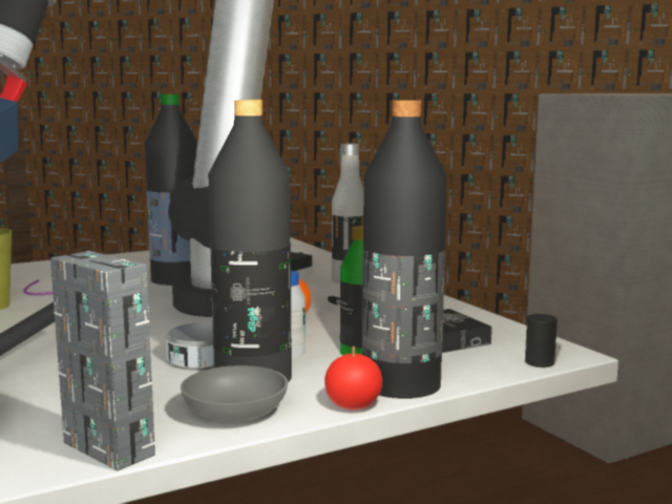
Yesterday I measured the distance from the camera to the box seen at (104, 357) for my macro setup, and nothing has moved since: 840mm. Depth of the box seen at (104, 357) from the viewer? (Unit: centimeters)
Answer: 84cm.
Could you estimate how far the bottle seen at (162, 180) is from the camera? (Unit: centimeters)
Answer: 161.1cm.
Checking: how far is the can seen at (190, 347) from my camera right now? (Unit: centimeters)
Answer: 115.3cm.
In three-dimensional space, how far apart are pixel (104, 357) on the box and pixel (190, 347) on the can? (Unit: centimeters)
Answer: 31.6cm.
